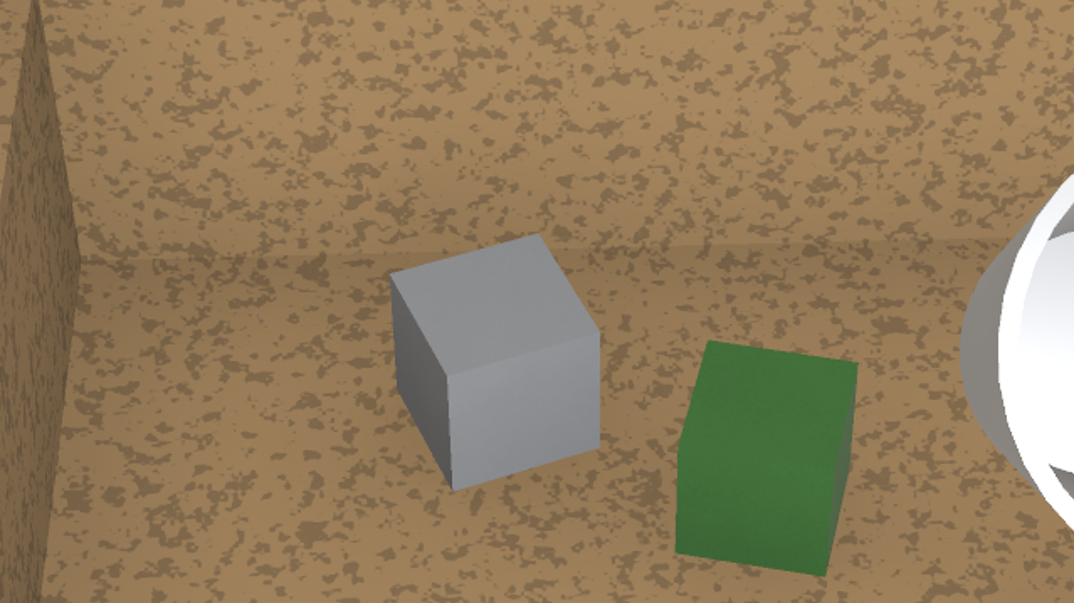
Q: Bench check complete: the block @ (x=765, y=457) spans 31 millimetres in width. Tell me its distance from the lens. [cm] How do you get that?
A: True span = 3.1 cm (as stated)
Edges: (680, 444), (847, 470)
Span in pixels = √((847 − 680)² + (470 − 444)²) = 169 px
Focal length ≈ 2960 px
Distance = focal length × true span / span in pixels = 2960 × 3.1 / 169 = 54.3 cm
